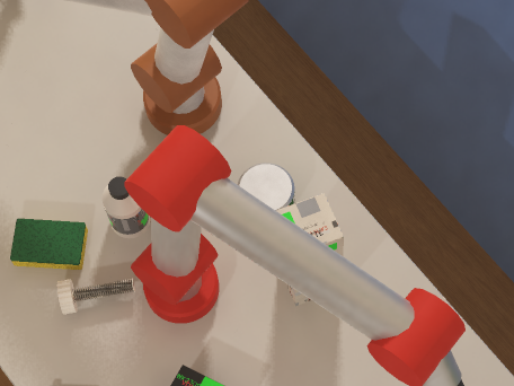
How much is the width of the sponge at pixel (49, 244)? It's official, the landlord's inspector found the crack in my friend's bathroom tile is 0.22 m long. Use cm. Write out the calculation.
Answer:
Depth: about 185.3 cm
Opposite edges: (47, 266), (50, 220)
Size in the image = sqrt((50 - 47)^2 + (266 - 220)^2) = 46 px
Focal length: about 1280 px
Physical size = depth * size in the image / focal length = 185.3 * 46 / 1280 = 6.7 cm
